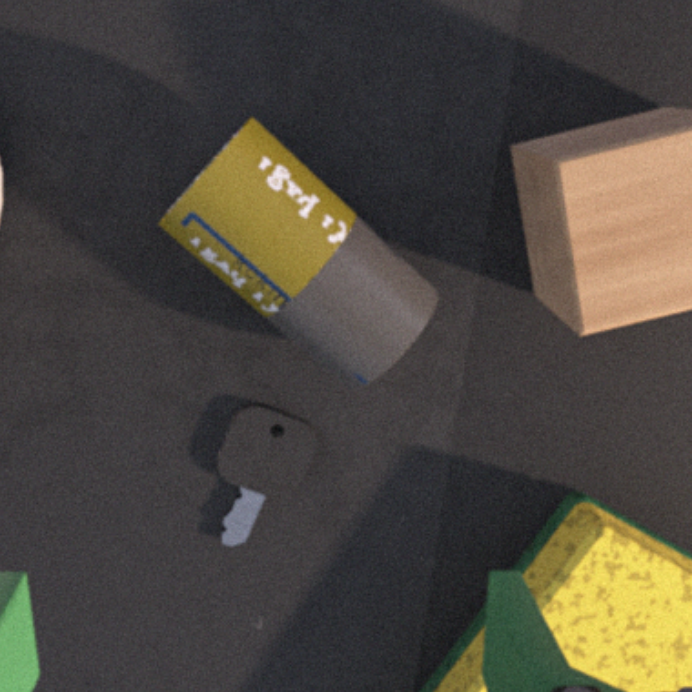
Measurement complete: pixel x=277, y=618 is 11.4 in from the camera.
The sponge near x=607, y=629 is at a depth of 10.5 in.
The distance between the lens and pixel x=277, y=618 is 11.4 in.
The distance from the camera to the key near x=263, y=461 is 10.5 in.
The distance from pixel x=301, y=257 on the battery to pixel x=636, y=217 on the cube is 3.2 in.
